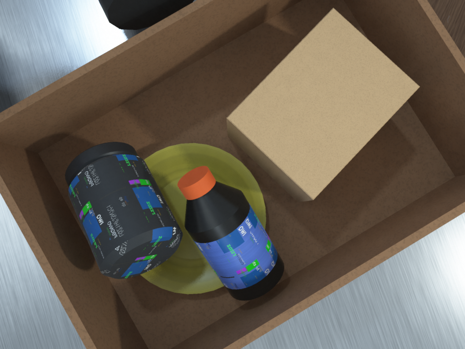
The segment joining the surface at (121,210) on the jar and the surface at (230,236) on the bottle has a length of 9 cm.
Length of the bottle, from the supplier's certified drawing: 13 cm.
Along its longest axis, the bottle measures 13 cm.
